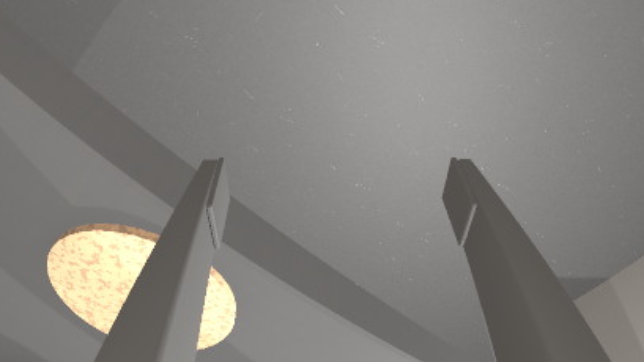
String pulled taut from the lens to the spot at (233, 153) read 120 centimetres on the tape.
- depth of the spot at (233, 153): 120 centimetres
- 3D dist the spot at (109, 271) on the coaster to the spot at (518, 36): 108.7 centimetres
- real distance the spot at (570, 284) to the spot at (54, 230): 194.7 centimetres
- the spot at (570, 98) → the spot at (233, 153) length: 97.9 centimetres
